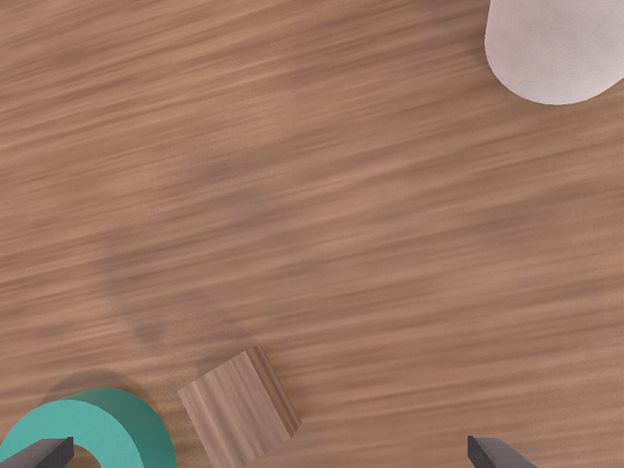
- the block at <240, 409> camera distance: 13.8 centimetres
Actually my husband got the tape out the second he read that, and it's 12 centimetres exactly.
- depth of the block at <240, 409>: 12 centimetres
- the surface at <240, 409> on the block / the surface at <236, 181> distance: 7.1 centimetres
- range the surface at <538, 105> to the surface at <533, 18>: 4 centimetres
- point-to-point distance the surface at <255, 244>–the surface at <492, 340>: 7.7 centimetres
